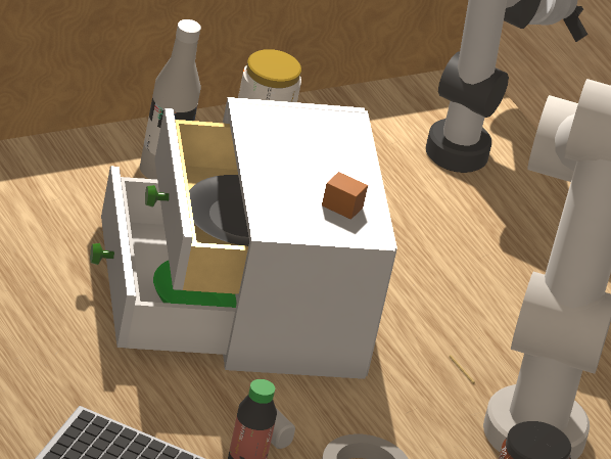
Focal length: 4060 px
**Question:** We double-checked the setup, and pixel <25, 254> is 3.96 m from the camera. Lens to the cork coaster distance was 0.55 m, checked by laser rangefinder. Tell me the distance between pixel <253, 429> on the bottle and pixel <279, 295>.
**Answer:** 0.16 m.

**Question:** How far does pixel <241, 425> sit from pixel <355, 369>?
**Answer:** 0.2 m.

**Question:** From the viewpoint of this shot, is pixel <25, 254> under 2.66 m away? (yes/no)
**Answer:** No.

